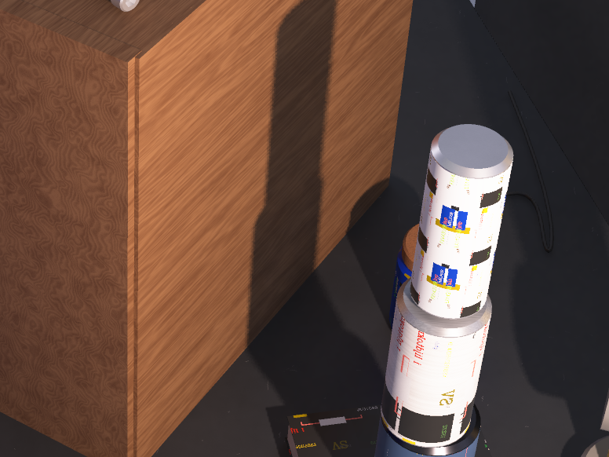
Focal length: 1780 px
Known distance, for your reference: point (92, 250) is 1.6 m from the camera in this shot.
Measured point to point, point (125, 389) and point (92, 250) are 0.17 m apart.
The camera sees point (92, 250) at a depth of 1.6 m.
